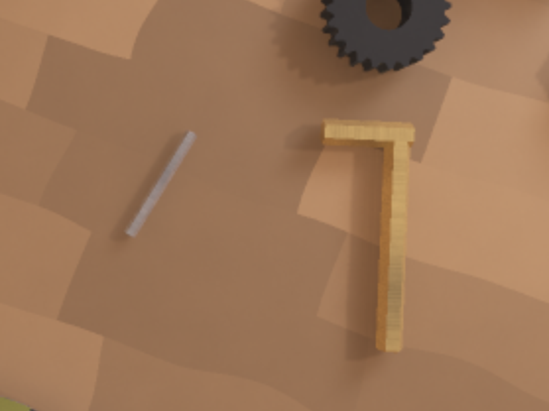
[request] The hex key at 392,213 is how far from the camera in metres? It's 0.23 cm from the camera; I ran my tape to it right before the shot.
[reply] It looks closer to 0.232 m, so I'd double-check that 0.23 cm.
